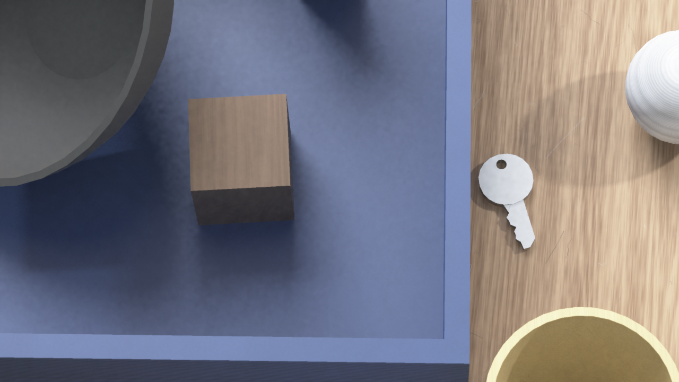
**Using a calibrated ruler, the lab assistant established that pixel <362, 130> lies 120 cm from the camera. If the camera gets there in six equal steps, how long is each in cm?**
20

